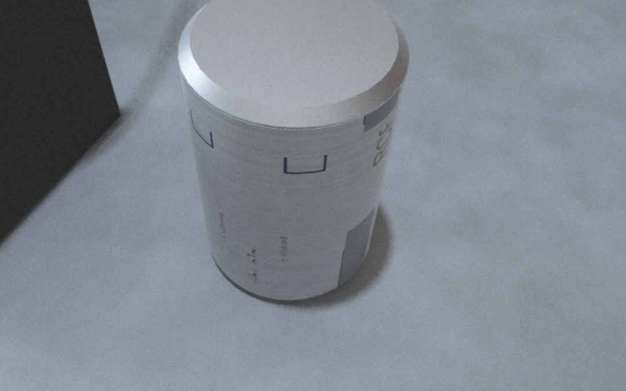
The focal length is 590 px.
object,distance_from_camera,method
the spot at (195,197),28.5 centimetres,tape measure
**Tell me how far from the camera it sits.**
28.5 centimetres

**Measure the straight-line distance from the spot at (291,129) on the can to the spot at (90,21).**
approx. 14.7 centimetres

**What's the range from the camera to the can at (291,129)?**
approx. 16.9 centimetres

